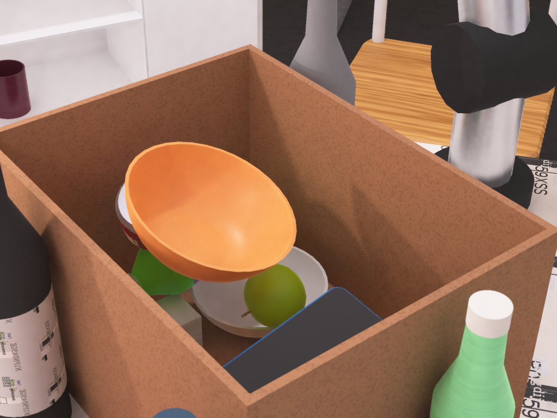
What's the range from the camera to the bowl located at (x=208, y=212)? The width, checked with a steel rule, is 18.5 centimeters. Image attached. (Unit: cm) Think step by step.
Actual size = 18.5 cm, as given
Edges: (126, 174), (287, 254)
Apparent size = √((287 − 126)² + (254 − 174)²) = 180 px
Focal length ≈ 990 px
Distance = focal length × actual size / apparent size = 990 × 18.5 / 180 = 101.8 cm
